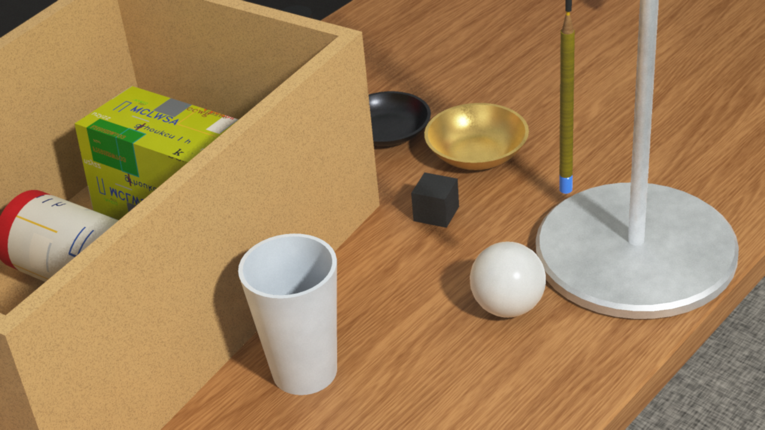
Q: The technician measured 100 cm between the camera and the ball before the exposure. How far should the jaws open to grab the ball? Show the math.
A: Distance ≈ 100.0 cm (from the question)
Edge pixels: (470, 279), (545, 279)
Size in the image = 545 − 470 = 75 px
Focal length ≈ 1290 px
Actual size = distance × size in the image / focal length = 100.0 × 75 / 1290 = 5.8 cm
